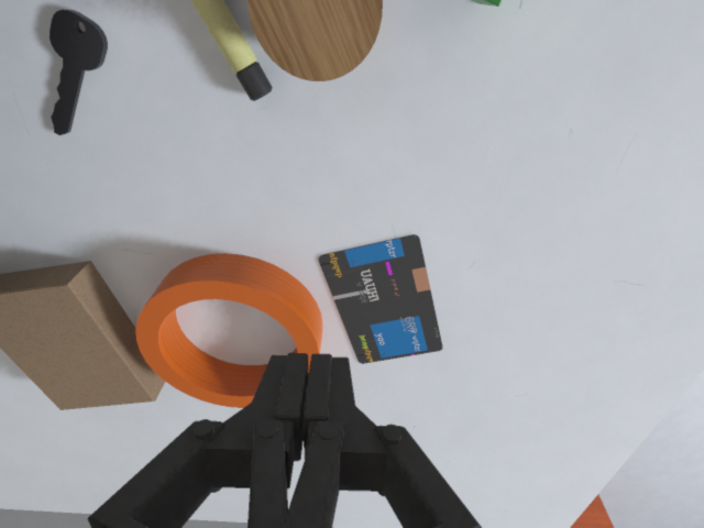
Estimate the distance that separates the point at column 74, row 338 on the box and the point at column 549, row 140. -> 261 millimeters.
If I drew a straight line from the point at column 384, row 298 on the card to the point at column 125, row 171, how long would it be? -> 143 millimeters.
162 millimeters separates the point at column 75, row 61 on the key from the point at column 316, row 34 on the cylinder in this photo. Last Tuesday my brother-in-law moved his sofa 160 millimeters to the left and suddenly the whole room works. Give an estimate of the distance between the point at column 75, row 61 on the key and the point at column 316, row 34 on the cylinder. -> 162 millimeters.
